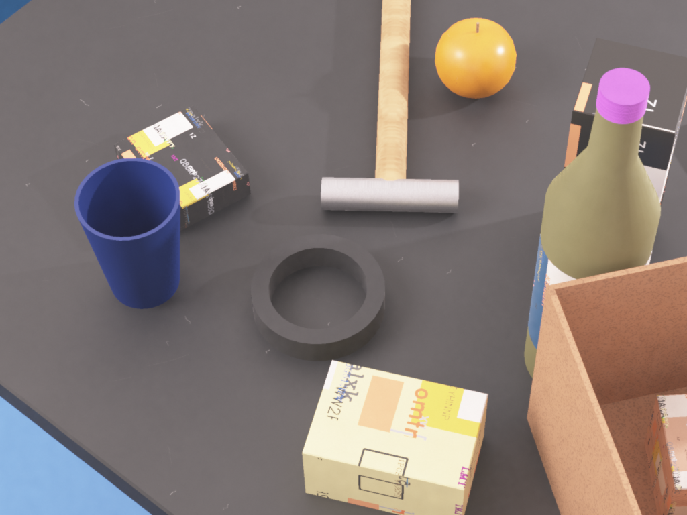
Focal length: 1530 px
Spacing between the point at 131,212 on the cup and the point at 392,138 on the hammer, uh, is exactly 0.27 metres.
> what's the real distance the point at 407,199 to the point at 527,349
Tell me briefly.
0.2 metres
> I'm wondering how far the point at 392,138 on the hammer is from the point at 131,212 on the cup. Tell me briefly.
It's 0.27 metres.
